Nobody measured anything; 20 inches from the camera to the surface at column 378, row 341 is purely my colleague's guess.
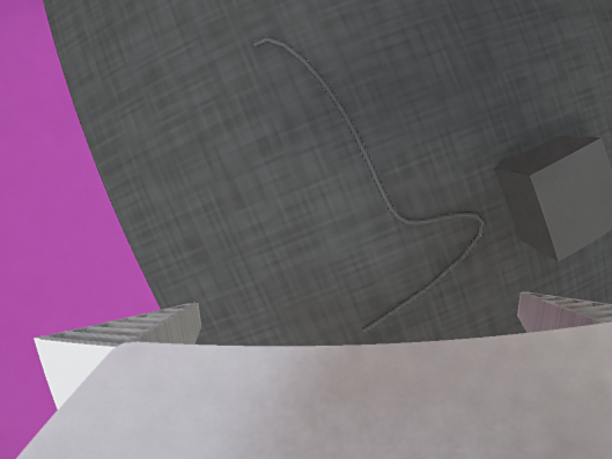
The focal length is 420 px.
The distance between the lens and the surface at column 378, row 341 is 12 inches.
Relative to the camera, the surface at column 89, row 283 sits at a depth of 48 inches.
